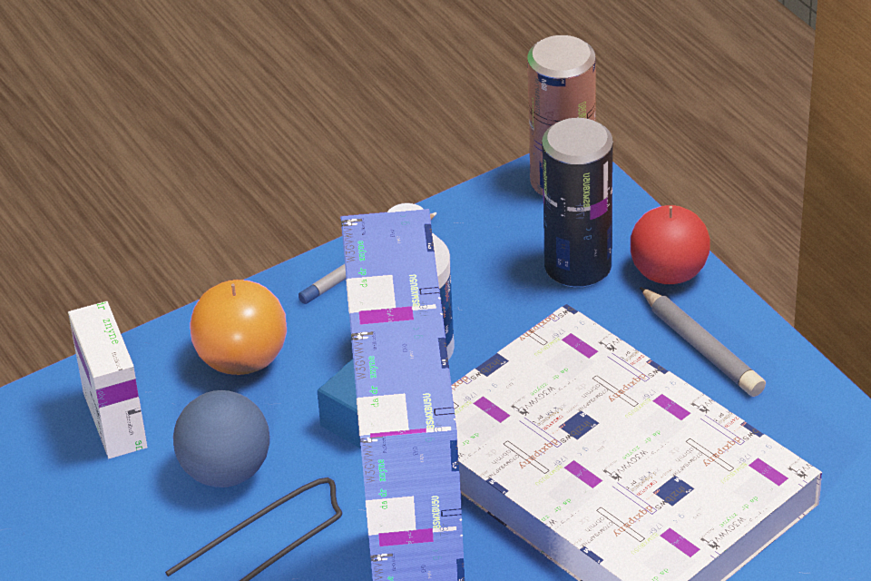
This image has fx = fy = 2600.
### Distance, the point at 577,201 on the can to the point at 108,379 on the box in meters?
0.38

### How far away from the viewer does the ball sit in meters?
1.84

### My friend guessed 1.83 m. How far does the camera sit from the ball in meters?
1.84

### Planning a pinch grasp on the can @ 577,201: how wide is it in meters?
0.05

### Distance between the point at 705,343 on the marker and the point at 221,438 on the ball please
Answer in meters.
0.38

